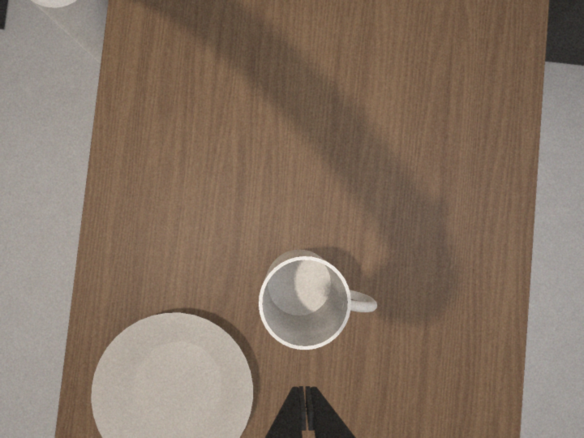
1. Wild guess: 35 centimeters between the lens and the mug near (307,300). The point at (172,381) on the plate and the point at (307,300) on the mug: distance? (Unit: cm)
18.9
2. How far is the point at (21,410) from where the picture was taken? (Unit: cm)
103.5
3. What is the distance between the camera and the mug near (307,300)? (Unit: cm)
38.9
